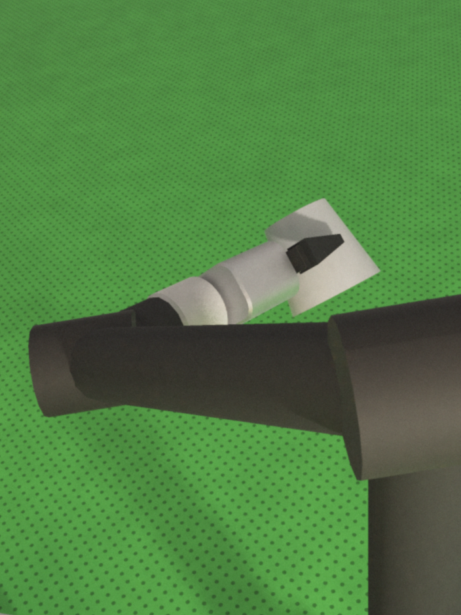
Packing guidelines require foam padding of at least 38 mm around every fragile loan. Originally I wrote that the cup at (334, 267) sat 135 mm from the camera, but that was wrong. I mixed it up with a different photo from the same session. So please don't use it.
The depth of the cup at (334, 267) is 740 mm.
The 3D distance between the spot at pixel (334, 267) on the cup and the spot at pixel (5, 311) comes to 771 mm.
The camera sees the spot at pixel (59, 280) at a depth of 1414 mm.
